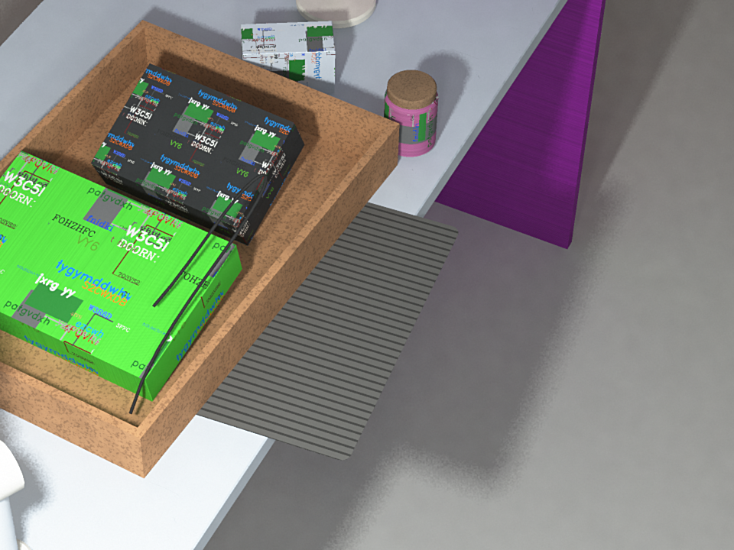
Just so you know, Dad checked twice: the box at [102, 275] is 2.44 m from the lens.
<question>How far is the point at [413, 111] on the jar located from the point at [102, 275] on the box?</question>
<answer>0.48 m</answer>
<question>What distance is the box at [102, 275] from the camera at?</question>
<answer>2.44 m</answer>
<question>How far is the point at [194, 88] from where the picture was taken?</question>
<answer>2.6 m</answer>
